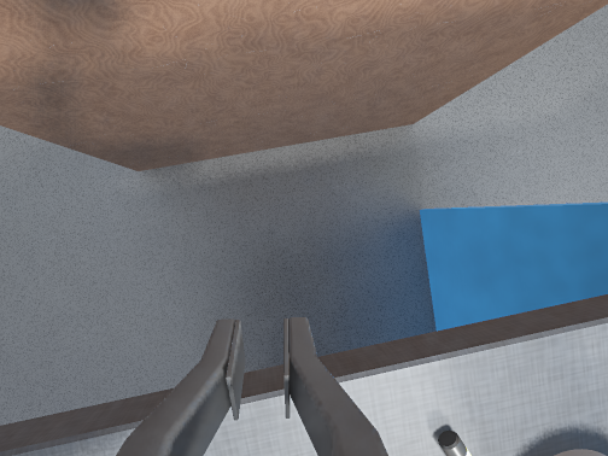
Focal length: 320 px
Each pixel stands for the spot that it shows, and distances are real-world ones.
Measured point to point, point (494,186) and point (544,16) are 72.2 centimetres apart.
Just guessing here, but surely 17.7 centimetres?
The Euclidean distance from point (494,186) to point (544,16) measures 72.2 centimetres.
